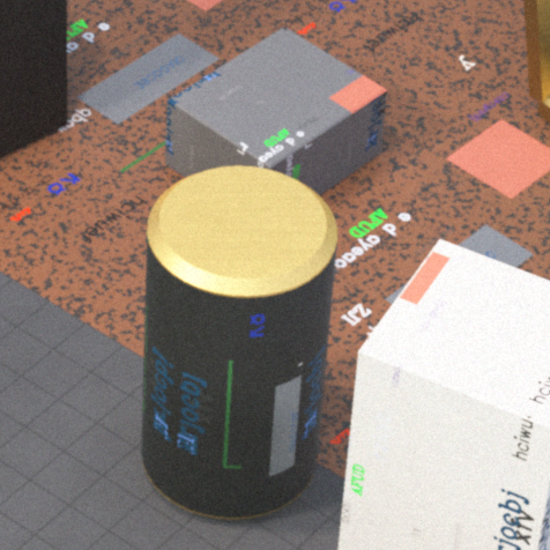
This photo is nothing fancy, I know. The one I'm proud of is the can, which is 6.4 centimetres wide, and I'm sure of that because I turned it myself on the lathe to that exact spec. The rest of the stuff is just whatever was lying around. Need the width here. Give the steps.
Real span ≈ 6.4 cm (as stated)
Answer: 6.4 cm
